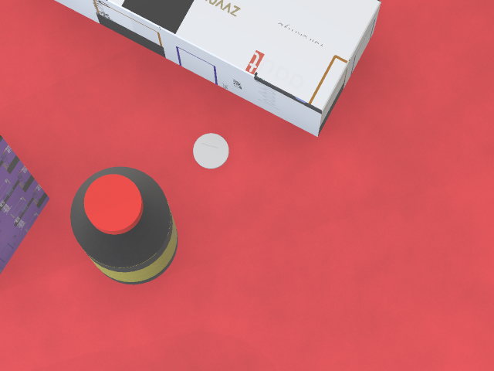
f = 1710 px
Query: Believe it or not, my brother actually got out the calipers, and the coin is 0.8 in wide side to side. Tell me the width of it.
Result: 0.8 in
